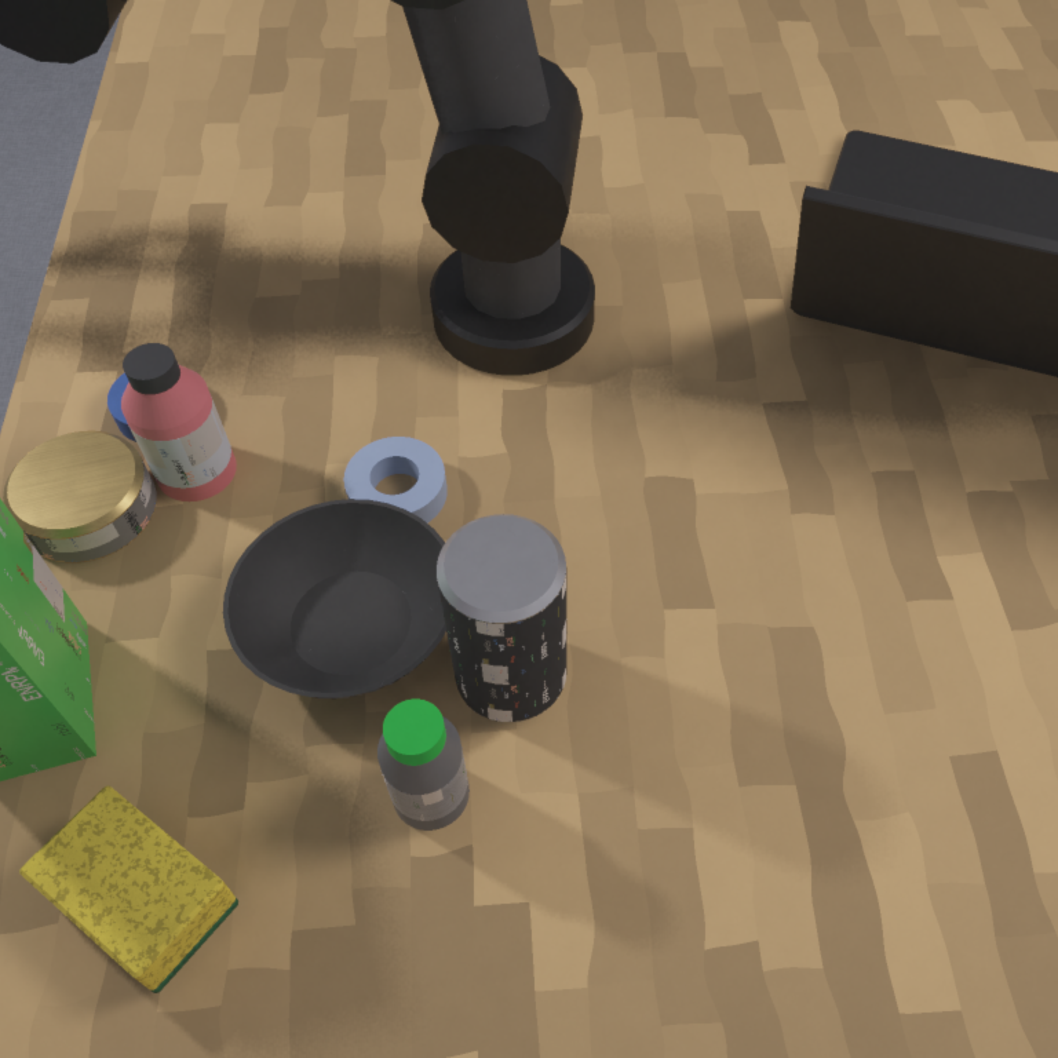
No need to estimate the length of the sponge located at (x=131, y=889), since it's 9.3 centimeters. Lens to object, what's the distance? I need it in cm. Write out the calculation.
Physical size ≈ 9.3 cm (from the question)
Edge pixels: (65, 826), (199, 948)
Size in the image = √((199 − 65)² + (948 − 826)²) = 181 px
Focal length ≈ 1120 px
Distance from the camera = focal length × physical size ÷ size in the image = 1120 × 9.3 ÷ 181 = 57.5 cm
